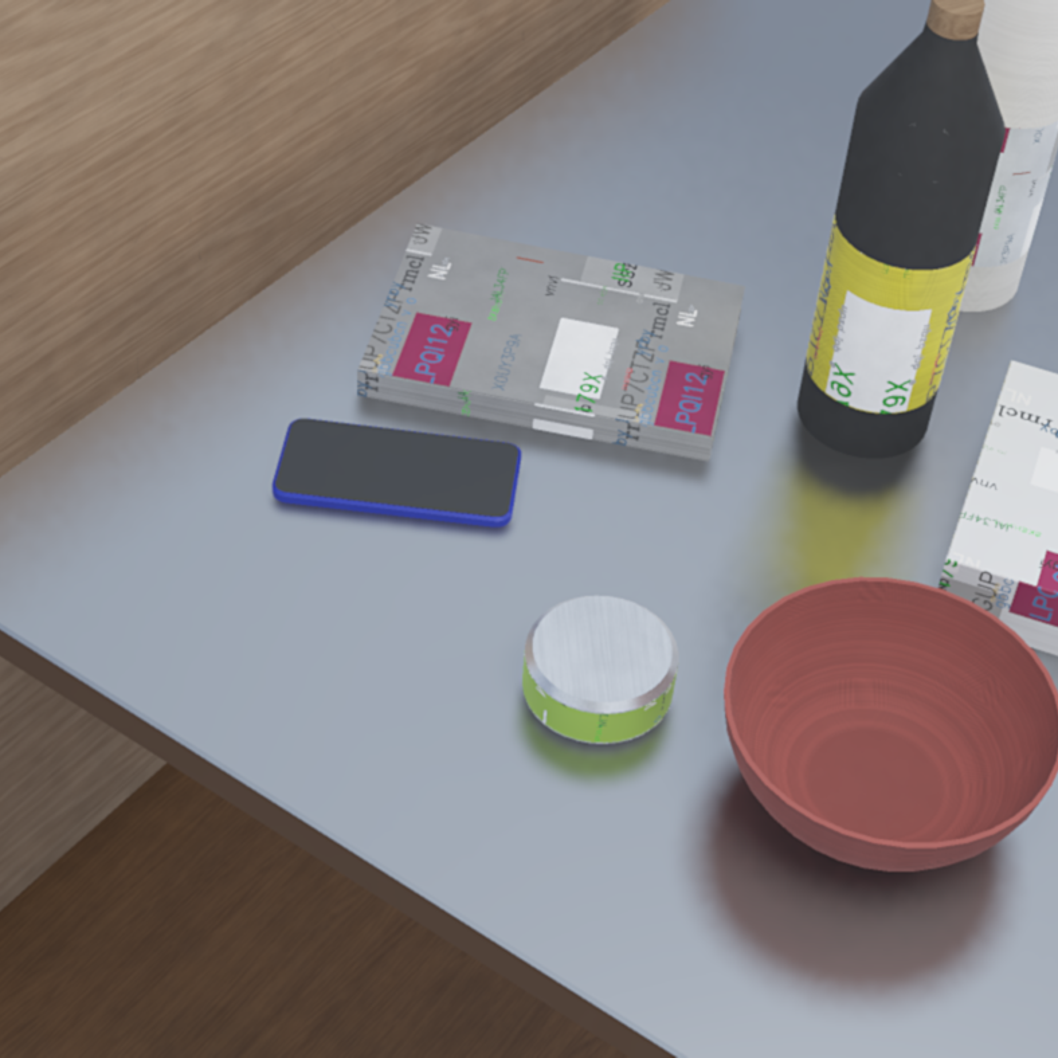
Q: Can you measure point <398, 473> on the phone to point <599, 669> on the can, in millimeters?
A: ~209mm
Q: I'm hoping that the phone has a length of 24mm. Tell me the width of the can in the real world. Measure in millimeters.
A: ~84mm
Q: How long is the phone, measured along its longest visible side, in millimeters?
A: ~141mm
